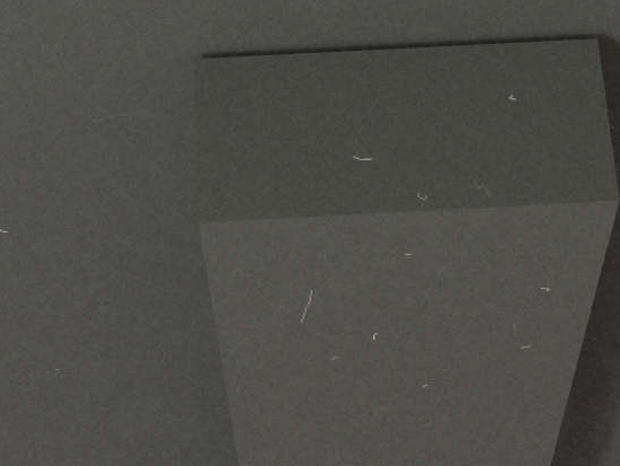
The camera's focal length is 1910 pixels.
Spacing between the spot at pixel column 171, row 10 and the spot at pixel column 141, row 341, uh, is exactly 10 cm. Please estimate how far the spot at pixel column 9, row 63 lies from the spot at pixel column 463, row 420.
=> 9.5 cm
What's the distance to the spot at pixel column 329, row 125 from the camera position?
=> The camera is 24 cm from the spot at pixel column 329, row 125.
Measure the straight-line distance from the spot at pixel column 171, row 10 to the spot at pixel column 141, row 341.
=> 10 cm, going by the figure you gave.
